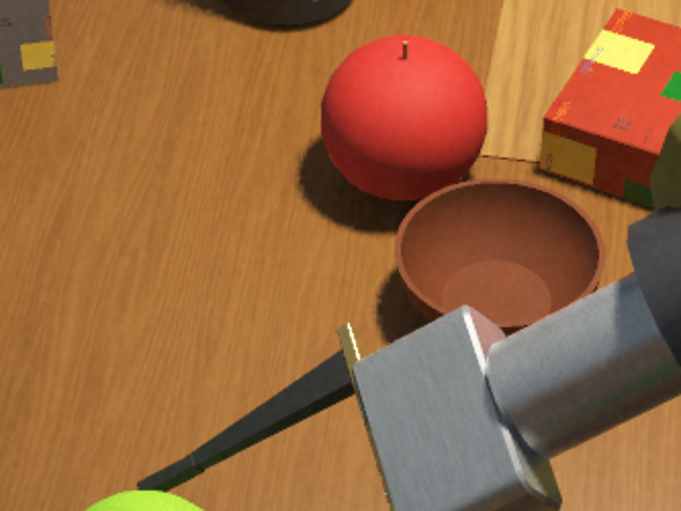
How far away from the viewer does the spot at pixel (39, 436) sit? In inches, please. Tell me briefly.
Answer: About 41.8 inches from the camera.
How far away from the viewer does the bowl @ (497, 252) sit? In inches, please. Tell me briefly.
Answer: Roughly 44.8 inches.
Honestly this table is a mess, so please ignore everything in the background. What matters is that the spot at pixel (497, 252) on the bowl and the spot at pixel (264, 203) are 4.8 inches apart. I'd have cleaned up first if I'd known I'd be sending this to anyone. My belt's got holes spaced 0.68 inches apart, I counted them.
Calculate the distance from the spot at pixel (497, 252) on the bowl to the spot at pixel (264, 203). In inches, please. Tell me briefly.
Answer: Straight line: 4.8 inches.
